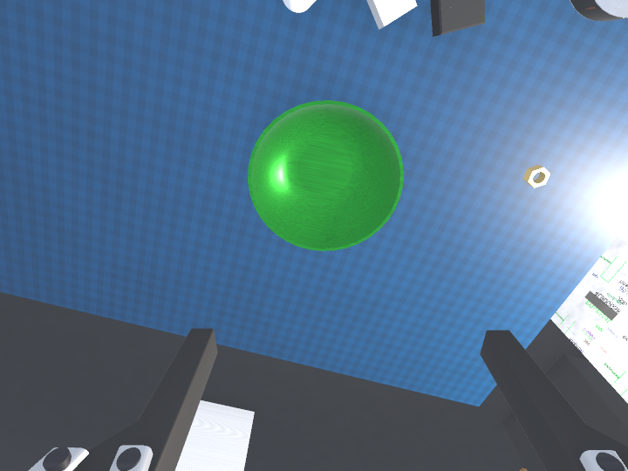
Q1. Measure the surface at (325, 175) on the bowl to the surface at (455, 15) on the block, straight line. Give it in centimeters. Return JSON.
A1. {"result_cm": 17.4}

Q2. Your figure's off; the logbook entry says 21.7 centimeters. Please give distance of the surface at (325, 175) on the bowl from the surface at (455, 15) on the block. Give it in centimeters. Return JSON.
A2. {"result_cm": 21.7}

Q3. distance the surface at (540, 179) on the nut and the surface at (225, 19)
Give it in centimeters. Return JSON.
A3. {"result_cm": 42.8}

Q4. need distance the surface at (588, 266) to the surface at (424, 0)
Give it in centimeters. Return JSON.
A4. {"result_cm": 43.9}

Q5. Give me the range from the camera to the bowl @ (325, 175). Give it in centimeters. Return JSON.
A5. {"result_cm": 44.4}

